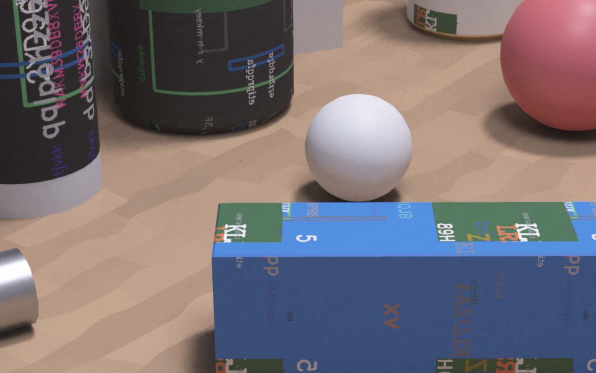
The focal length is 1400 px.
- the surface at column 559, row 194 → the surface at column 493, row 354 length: 14.3 centimetres
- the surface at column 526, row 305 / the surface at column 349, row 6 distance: 37.6 centimetres
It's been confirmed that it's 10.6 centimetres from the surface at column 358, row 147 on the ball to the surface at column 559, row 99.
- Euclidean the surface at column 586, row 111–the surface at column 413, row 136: 7.6 centimetres
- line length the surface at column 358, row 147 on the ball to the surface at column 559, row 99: 10.6 centimetres
